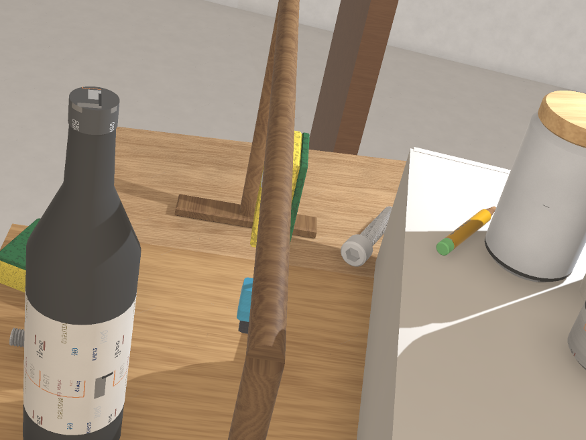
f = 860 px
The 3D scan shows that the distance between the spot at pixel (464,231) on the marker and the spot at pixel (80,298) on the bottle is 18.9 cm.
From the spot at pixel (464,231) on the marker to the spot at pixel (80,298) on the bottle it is 18.9 cm.
